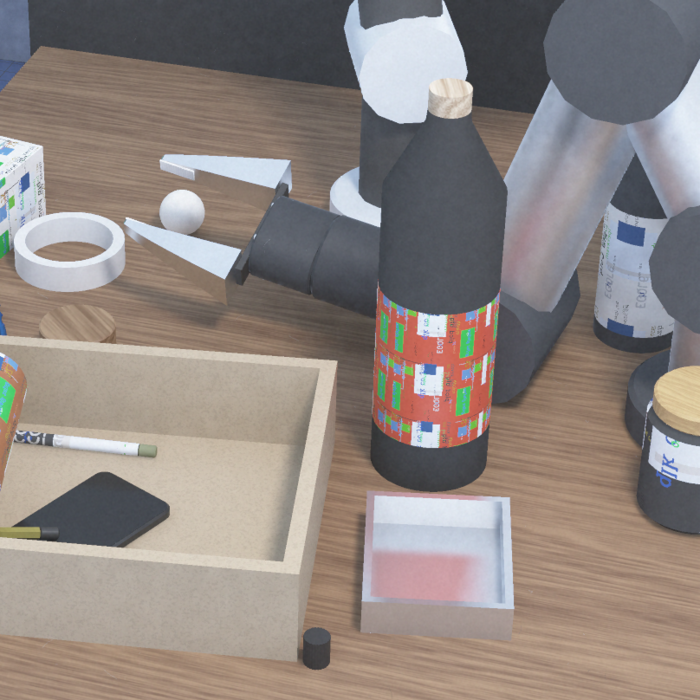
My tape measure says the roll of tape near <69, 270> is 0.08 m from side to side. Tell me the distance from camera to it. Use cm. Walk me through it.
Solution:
Real size = 8.0 cm (as stated)
Edges: (15, 252), (124, 252)
Apparent size = 124 − 15 = 109 px
Focal length ≈ 2330 px
Depth = focal length × real size ÷ apparent size = 2330 × 8.0 ÷ 109 = 171.0 cm
